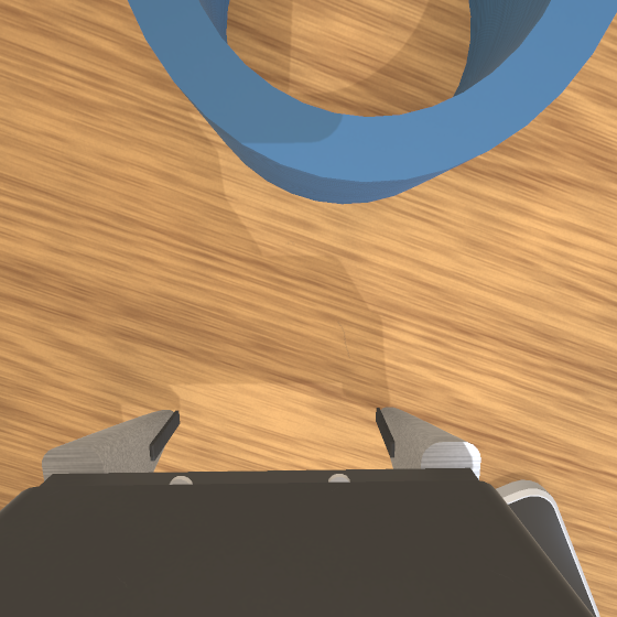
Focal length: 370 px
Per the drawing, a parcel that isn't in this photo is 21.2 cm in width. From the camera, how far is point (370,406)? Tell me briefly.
Relative to the camera, point (370,406) sits at a depth of 13.7 cm.
